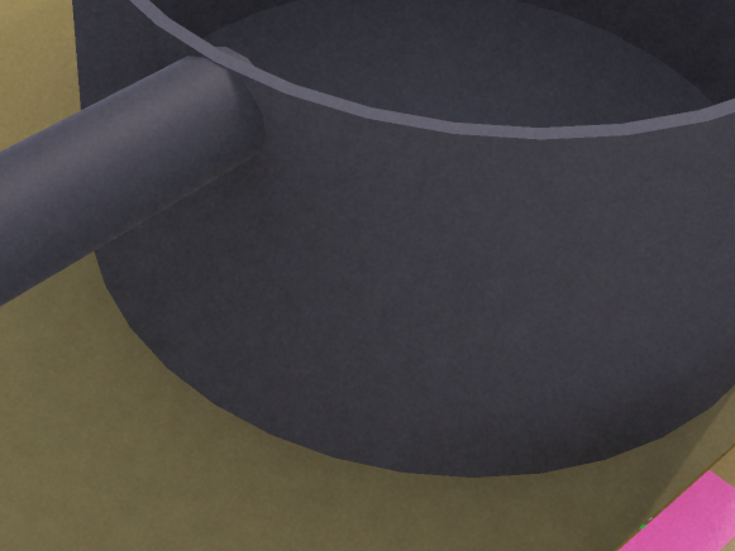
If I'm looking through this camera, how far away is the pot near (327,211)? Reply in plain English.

32.9 cm, roughly.

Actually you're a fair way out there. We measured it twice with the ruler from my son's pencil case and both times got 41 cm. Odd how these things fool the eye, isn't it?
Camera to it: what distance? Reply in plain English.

No need to estimate: it's 41 cm.

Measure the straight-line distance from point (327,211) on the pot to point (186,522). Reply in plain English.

9.5 cm

